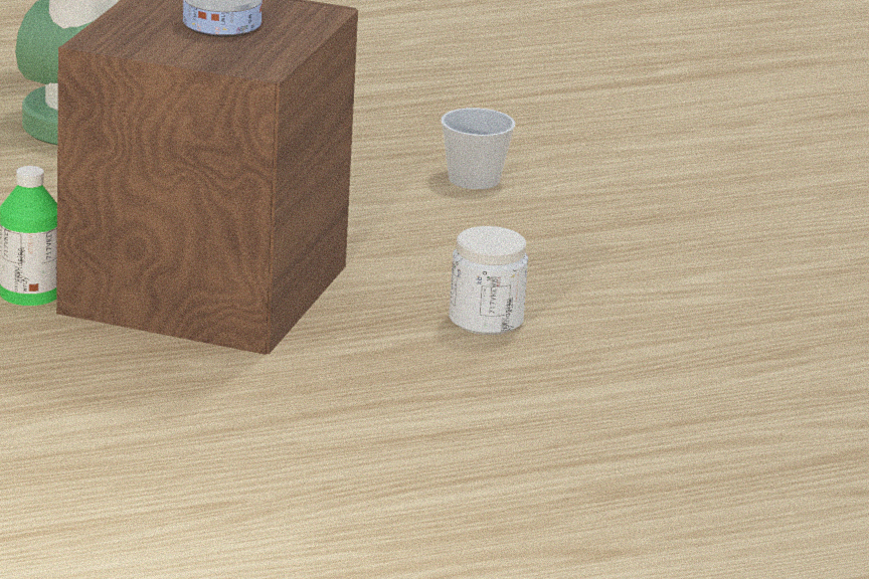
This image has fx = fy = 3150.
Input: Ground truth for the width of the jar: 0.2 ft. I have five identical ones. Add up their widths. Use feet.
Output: Going by the figure you gave, it's 1 ft.
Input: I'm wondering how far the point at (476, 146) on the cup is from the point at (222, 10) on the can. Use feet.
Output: It comes to 1.3 ft.
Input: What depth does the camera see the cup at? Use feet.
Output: 9.5 ft.
